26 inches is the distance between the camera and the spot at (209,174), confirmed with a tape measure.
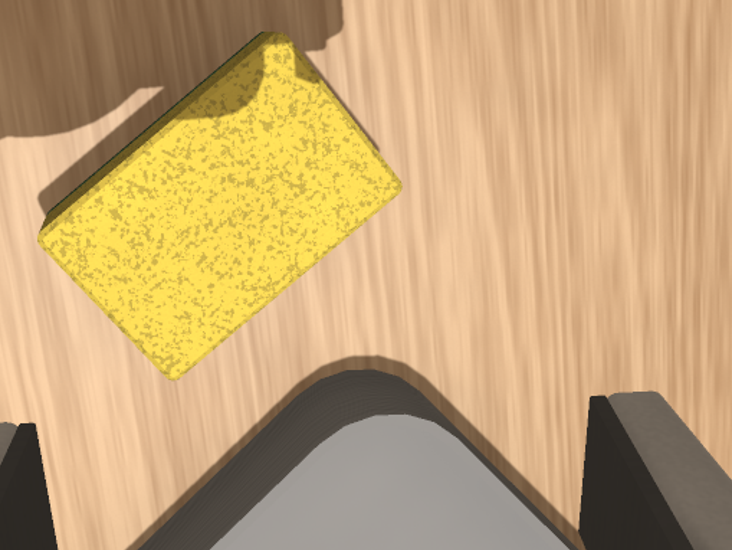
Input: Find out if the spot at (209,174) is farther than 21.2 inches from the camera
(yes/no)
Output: Yes
